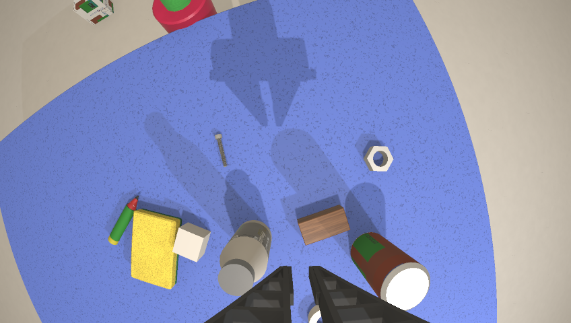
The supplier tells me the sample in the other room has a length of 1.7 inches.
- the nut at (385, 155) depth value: 14 inches.
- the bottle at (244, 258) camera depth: 9 inches.
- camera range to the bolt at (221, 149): 14 inches.
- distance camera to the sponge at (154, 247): 13 inches.
